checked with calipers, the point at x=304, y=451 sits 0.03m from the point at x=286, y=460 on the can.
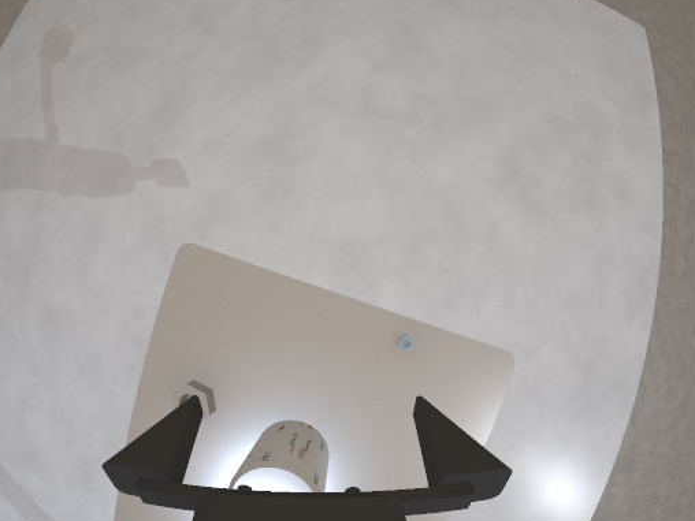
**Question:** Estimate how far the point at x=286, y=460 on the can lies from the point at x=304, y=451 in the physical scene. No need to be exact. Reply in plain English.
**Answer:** Straight line: 0.03m.

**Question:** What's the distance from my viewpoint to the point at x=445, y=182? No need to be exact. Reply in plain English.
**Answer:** 0.37m.

